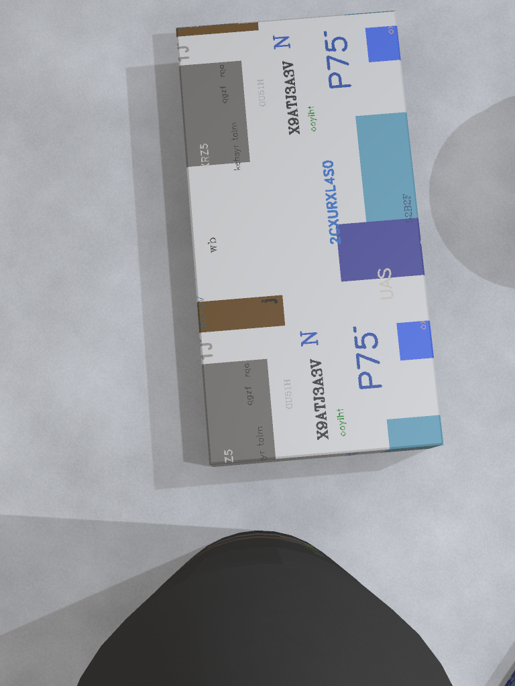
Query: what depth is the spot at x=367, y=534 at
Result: 17.7 inches
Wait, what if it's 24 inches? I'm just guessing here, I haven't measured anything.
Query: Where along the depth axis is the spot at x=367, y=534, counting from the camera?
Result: 17.7 inches
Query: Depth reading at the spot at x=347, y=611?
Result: 8.3 inches
